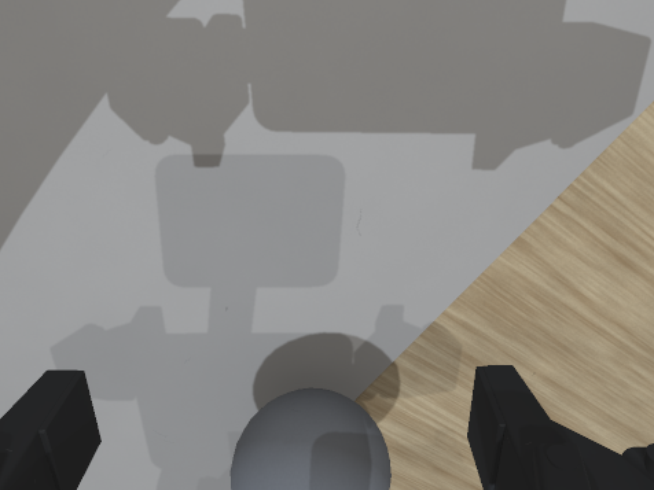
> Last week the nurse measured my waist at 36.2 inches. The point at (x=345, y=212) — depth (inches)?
6.7 inches
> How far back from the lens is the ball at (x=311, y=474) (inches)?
6.5 inches
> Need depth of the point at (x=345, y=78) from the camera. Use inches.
5.8 inches
